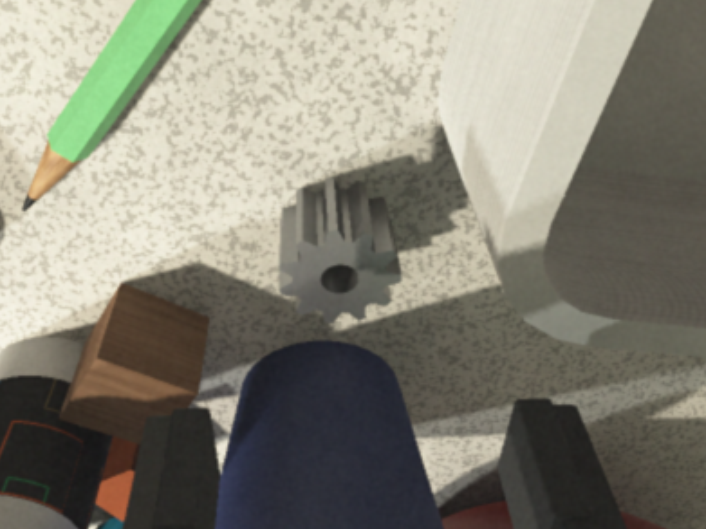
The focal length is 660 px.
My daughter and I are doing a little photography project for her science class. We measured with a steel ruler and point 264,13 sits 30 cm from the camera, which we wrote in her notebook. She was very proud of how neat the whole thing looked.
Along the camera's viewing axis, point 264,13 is 30 cm out.
